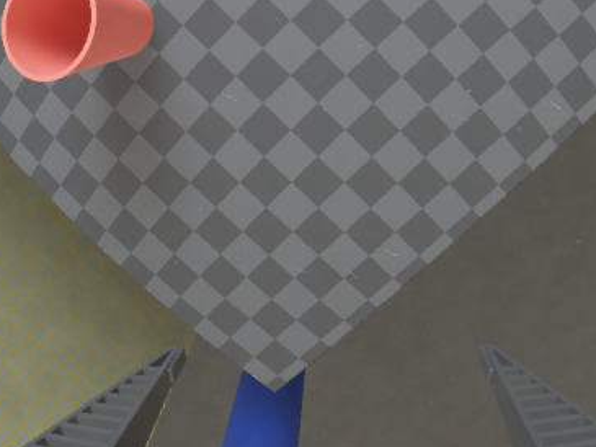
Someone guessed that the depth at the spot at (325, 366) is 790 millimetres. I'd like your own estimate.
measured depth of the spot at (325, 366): 1183 millimetres
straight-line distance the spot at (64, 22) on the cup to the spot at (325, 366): 1044 millimetres
